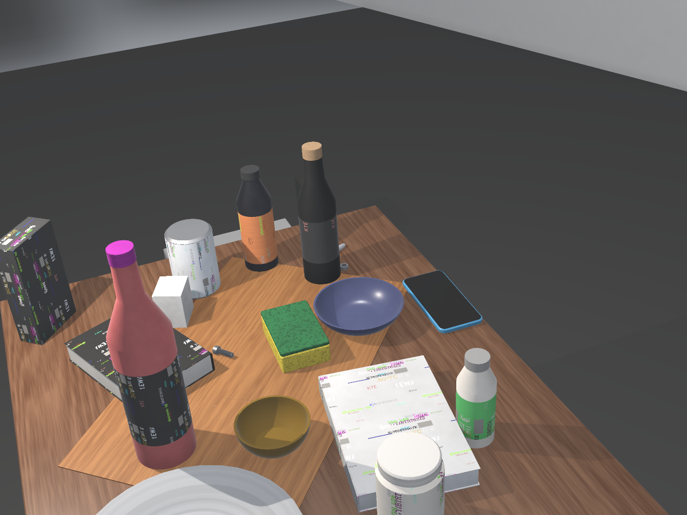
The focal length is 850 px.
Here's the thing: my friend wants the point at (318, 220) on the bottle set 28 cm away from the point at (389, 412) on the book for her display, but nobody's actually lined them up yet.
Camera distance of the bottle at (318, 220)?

approx. 131.2 cm

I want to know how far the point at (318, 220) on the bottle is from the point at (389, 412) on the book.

approx. 35.8 cm

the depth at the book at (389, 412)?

approx. 107.8 cm

